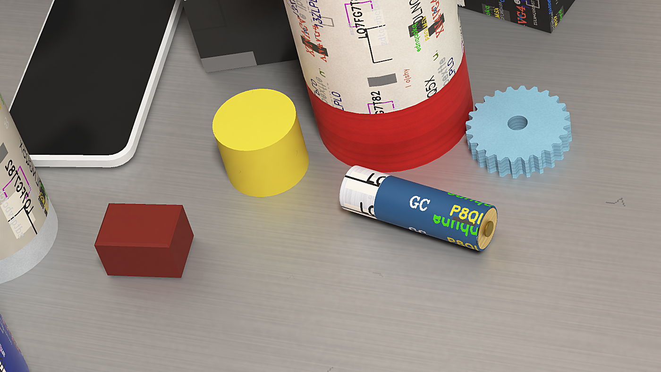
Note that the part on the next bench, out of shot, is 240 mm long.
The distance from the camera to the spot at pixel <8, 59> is 873 mm.
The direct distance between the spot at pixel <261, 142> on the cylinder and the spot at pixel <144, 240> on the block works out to 70 mm.
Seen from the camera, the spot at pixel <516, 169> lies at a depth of 750 mm.
